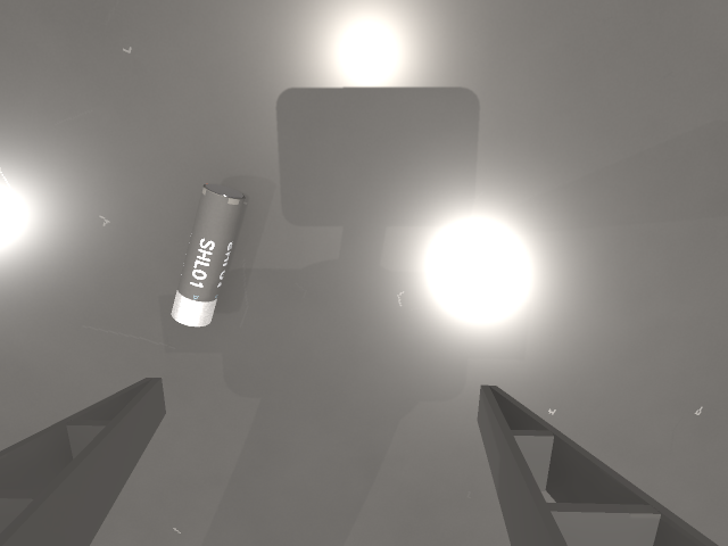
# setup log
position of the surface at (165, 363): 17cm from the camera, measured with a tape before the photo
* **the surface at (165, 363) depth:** 17cm
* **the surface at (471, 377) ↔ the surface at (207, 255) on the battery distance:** 9cm
